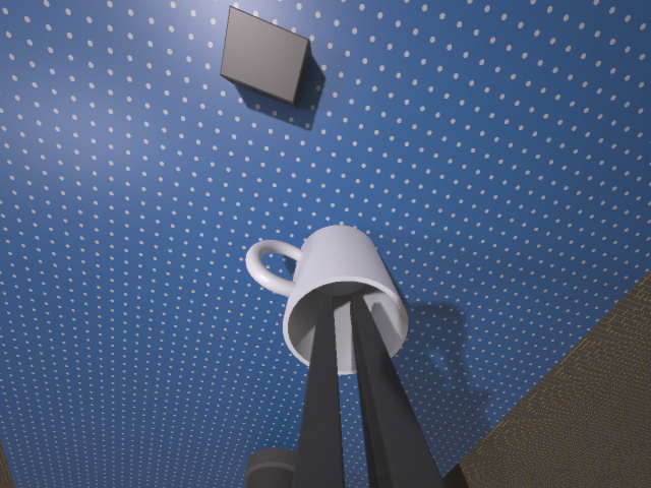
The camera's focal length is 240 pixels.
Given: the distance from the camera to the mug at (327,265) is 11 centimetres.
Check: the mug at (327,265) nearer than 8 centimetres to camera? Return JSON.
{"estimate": false}
